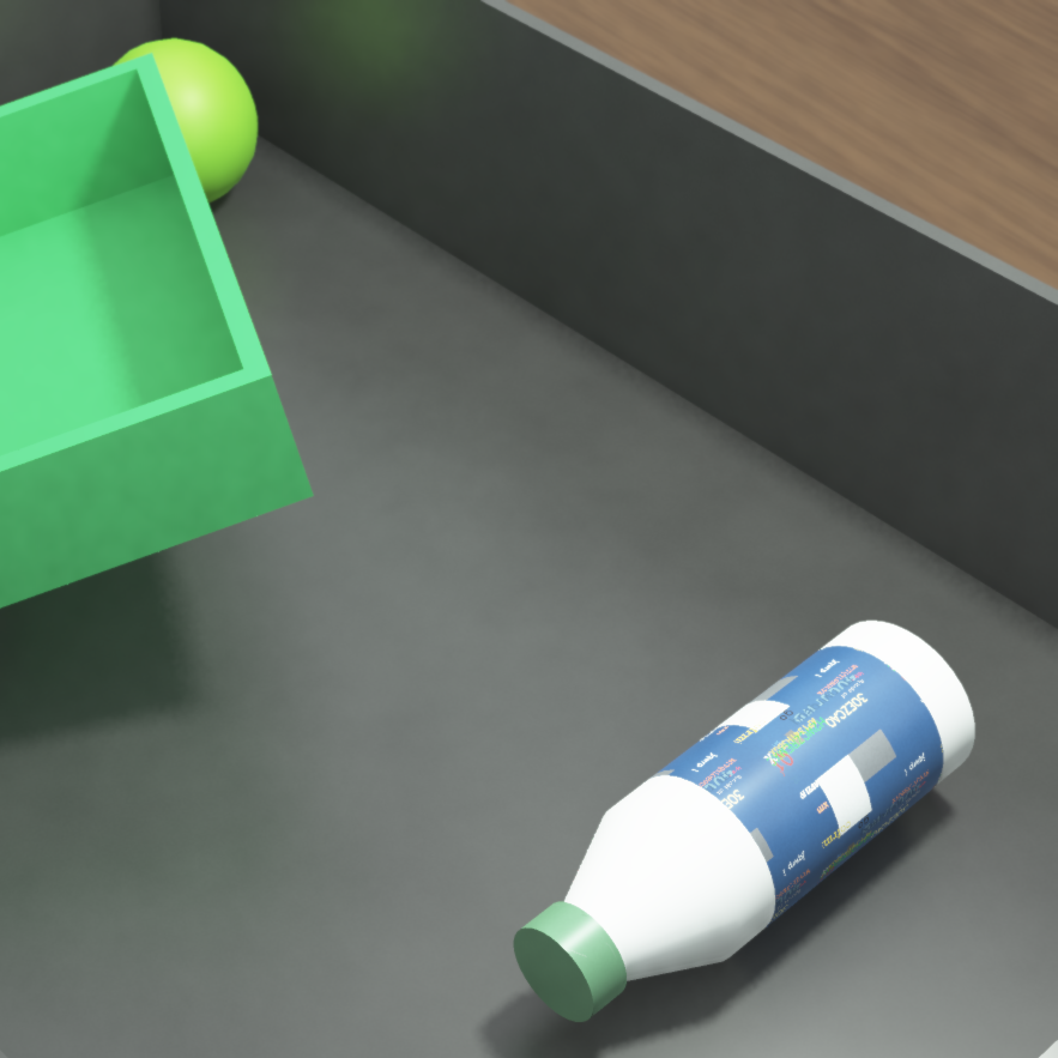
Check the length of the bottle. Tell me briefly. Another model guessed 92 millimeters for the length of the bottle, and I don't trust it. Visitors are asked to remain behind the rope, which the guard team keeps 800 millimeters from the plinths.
Around 156 millimeters long.
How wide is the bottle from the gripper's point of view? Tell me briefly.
roughly 51 millimeters
